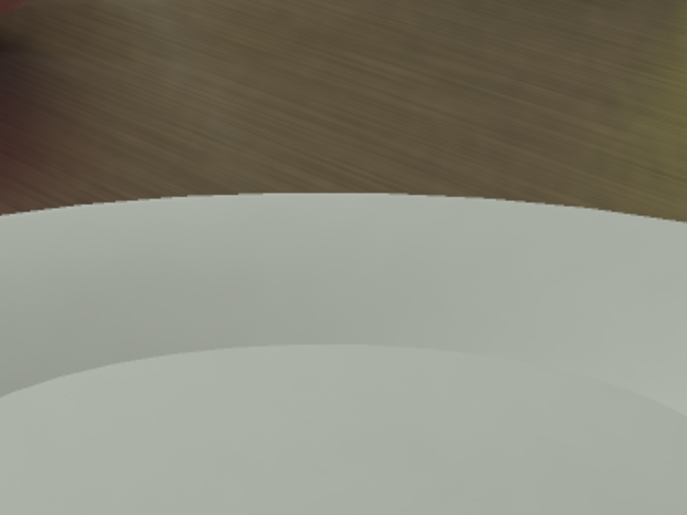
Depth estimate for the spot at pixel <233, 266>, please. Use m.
Close to 0.42 m.

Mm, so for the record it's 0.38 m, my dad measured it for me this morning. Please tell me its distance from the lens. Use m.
That's 0.38 m.

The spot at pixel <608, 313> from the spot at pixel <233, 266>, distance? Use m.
I get 0.054 m.

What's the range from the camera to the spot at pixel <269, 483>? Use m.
That's 0.315 m.

